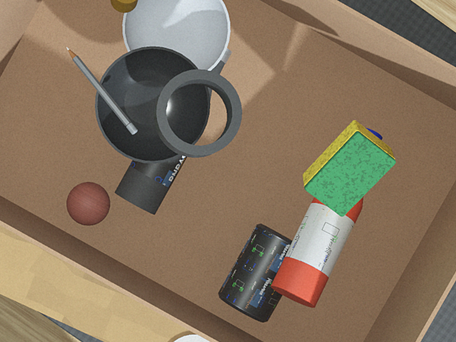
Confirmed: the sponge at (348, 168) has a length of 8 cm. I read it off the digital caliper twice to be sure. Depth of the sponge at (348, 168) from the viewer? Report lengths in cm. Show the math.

Actual size ≈ 8.0 cm (from the question)
Edges: (319, 200), (377, 138)
Apparent size = √((377 - 319)² + (200 - 138)²) = 85 px
Focal length ≈ 1050 px
Depth = focal length · actual size / apparent size = 1050 · 8.0 / 85 = 98.8 cm
